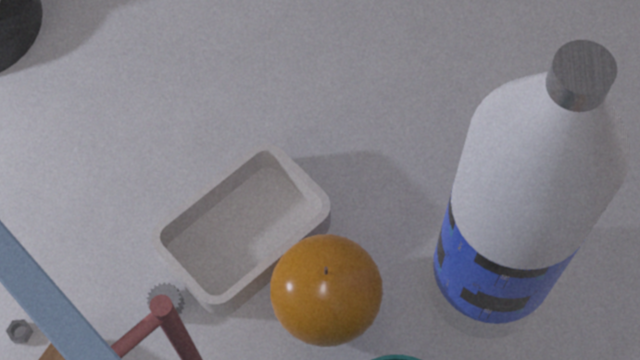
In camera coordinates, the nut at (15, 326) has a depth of 70 cm.
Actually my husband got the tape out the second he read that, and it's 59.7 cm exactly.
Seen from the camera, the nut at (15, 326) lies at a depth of 59.7 cm.
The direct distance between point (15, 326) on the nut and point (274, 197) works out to 18.8 cm.
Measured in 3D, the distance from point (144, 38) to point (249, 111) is 10.1 cm.
